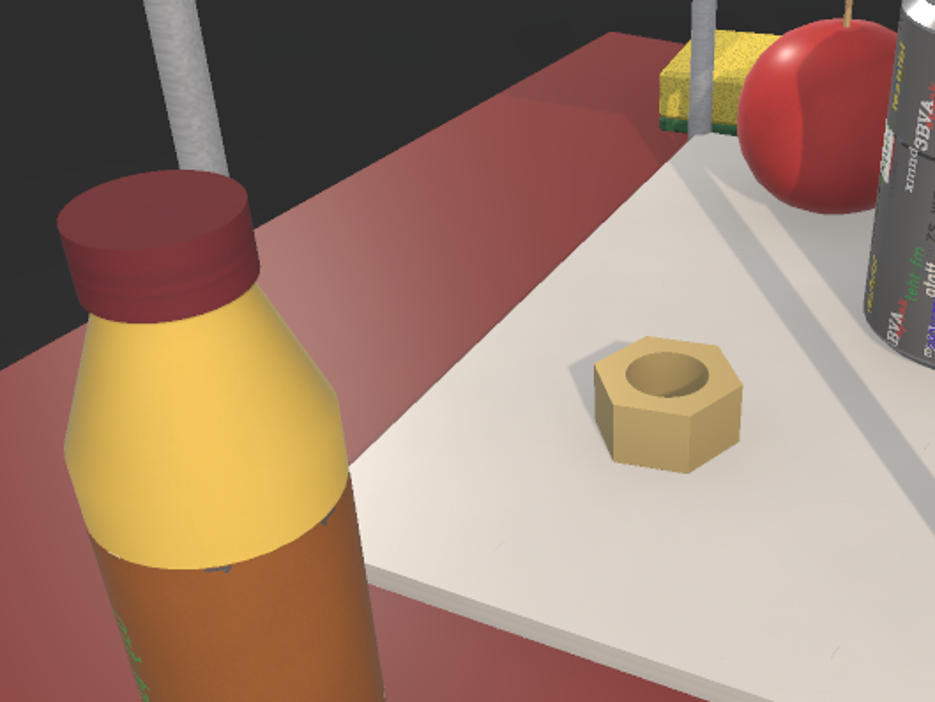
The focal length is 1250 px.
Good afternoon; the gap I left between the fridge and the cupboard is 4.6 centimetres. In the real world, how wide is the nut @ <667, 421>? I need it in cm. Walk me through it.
Distance from the camera ≈ 36.4 cm
Endpoints: (594, 404), (741, 404)
Apparent span = 741 - 594 = 147 px
Real span = distance from the camera * apparent span / focal length = 36.4 * 147 / 1250 = 4.3 cm
